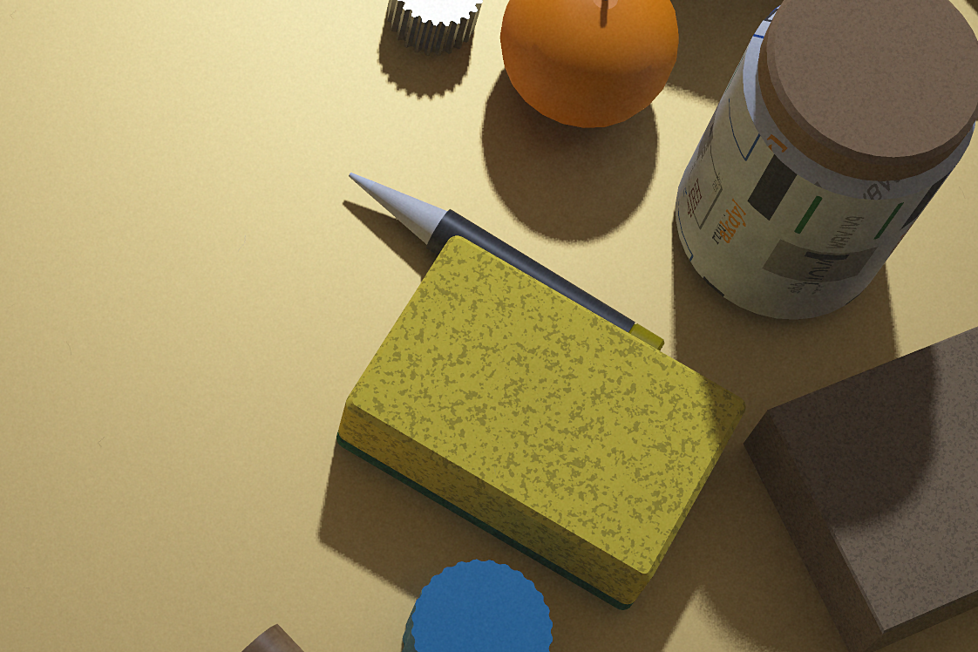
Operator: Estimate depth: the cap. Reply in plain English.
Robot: It's about 0.784 m away.
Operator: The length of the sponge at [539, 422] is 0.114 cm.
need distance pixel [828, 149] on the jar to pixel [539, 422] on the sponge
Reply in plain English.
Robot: roughly 0.131 m
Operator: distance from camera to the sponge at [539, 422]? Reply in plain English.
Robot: Roughly 0.802 m from the viewpoint.
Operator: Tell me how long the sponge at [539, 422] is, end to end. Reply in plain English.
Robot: About 0.114 m, going by the photo. Is 0.114 cm a typo?
